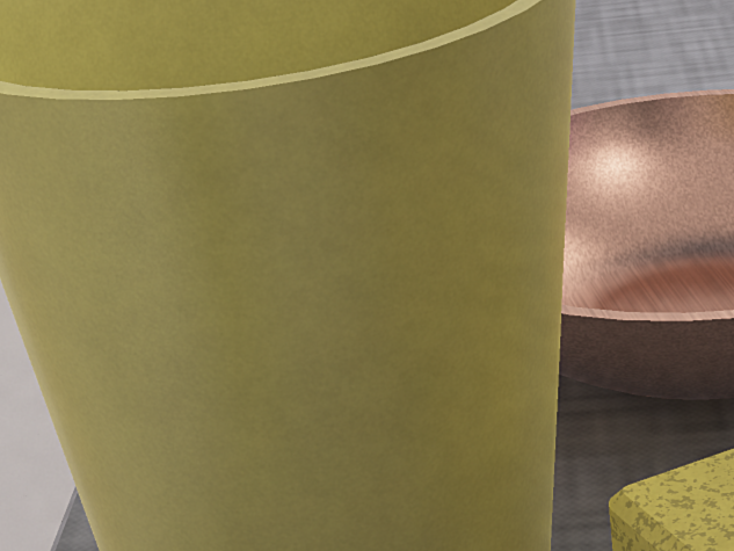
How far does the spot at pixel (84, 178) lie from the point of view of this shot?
22.7 centimetres.

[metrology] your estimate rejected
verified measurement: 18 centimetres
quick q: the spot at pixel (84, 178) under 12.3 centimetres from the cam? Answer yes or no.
No.

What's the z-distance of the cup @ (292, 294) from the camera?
18.3 centimetres.

